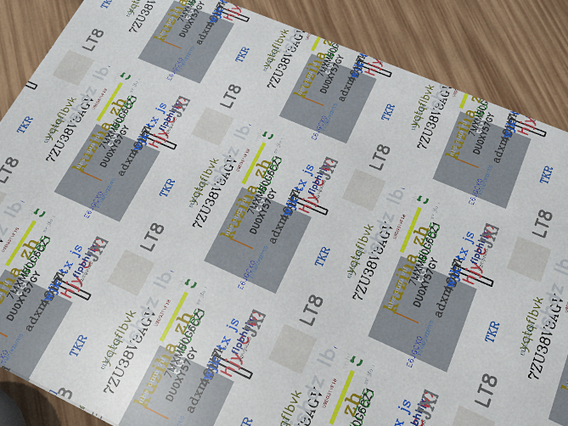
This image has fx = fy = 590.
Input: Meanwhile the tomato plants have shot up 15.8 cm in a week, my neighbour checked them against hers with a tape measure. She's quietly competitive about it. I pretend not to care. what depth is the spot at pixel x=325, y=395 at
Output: 17.4 cm
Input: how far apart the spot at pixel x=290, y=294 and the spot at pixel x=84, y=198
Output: 7.5 cm
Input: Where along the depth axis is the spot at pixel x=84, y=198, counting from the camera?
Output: 19.5 cm
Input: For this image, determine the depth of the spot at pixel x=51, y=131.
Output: 20.3 cm
